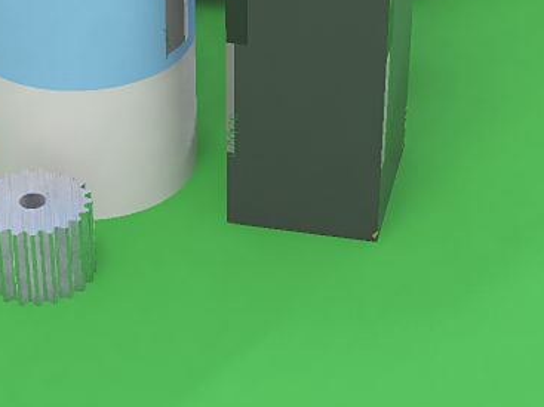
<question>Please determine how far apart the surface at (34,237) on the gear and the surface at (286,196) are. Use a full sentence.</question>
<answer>Measured point to point, the surface at (34,237) on the gear and the surface at (286,196) are 7 cm apart.</answer>
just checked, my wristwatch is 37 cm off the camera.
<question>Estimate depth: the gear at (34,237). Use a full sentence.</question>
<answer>Relative to the camera, the gear at (34,237) sits at a depth of 45 cm.</answer>
